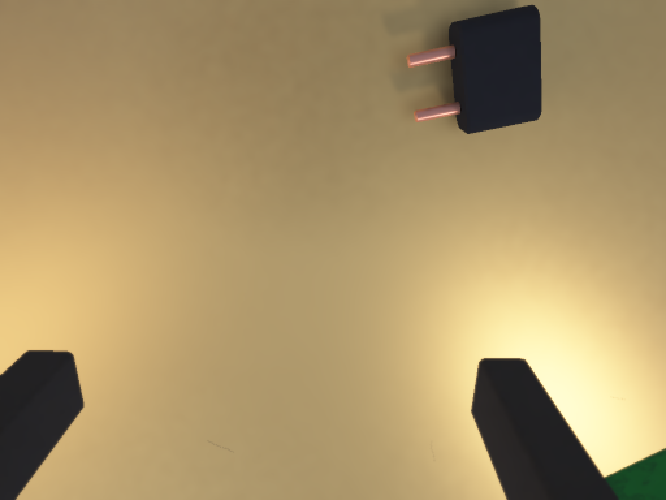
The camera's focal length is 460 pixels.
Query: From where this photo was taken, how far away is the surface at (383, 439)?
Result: 246 mm
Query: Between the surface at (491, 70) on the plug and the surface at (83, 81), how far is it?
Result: 146 mm
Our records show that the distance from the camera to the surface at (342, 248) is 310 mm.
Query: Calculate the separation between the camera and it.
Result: 310 mm
